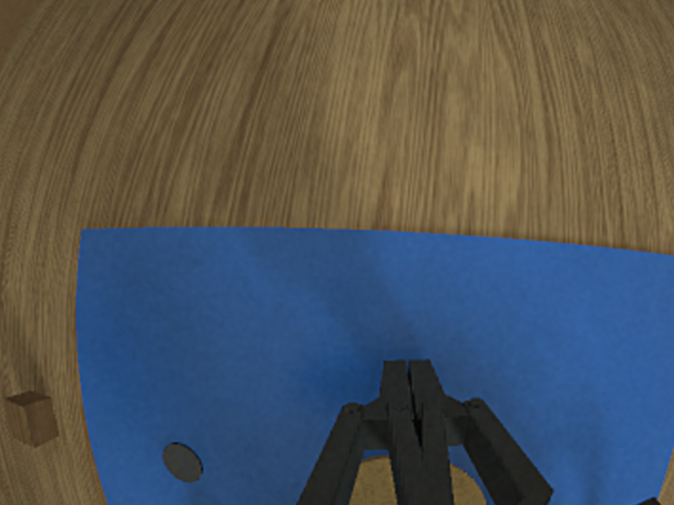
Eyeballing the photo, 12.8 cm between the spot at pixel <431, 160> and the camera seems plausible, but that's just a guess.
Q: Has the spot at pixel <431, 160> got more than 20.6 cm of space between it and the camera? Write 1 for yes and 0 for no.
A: 0
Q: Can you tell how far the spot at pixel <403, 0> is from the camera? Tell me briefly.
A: The depth of the spot at pixel <403, 0> is 16.7 cm.
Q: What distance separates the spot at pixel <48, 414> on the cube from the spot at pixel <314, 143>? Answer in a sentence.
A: From the spot at pixel <48, 414> on the cube to the spot at pixel <314, 143> it is 23.3 cm.
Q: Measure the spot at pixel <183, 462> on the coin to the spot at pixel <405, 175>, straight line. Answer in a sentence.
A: In the real scene, the spot at pixel <183, 462> on the coin and the spot at pixel <405, 175> are separated by 18.4 cm, point to point.
